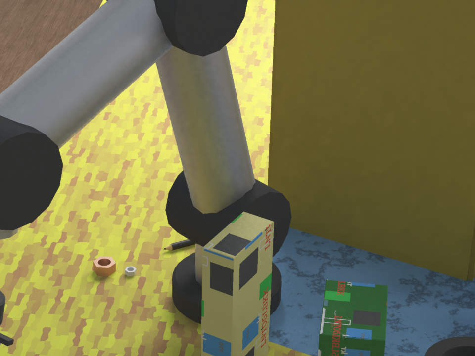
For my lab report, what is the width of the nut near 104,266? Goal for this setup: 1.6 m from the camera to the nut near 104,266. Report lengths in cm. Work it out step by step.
Depth ~ 169.4 cm
Endpoints: (93, 266), (115, 266)
Size in the image = 115 - 93 = 22 px
Focal length ~ 1320 px
Actual size = depth * size in the image / focal length = 169.4 * 22 / 1320 = 2.8 cm
